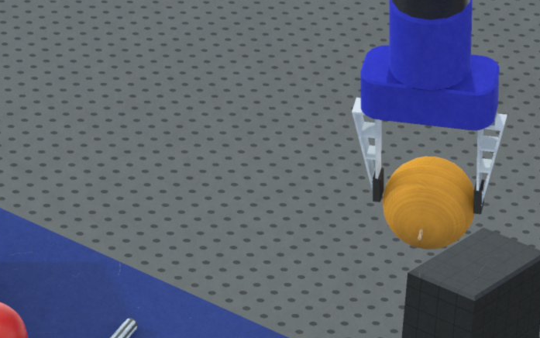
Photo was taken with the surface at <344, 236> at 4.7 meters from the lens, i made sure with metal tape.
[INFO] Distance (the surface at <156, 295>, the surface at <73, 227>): 1.85 meters
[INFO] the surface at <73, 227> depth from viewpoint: 4.67 meters
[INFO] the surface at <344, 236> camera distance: 4.7 meters
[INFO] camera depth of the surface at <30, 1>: 5.49 meters
